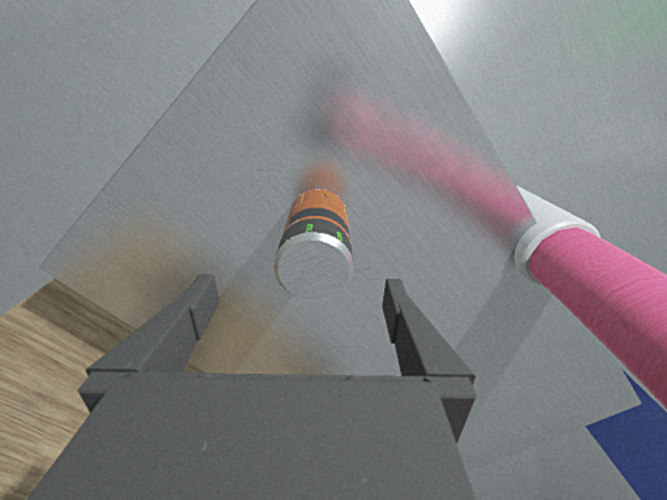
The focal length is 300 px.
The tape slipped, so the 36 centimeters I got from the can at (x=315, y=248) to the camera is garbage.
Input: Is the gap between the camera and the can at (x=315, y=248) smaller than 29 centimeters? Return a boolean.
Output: true
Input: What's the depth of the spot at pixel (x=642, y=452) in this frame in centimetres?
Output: Approximately 94 centimeters.
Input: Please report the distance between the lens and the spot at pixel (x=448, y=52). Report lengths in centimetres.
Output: 79 centimeters.
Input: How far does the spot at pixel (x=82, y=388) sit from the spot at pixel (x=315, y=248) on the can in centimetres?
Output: They're about 17 centimeters apart.
